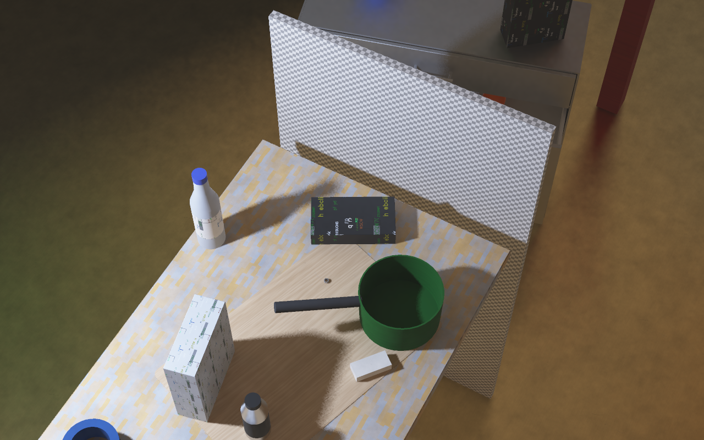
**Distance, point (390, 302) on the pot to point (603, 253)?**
My estimate is 1.31 meters.

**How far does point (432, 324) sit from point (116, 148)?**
roughly 1.76 meters

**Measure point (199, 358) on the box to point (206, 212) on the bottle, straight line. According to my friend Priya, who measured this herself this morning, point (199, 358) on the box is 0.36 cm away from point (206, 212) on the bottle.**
I think there's been a mix-up: it looks like 0.36 meters, not 0.36 cm.

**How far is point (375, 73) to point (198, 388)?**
Just about 0.73 meters.

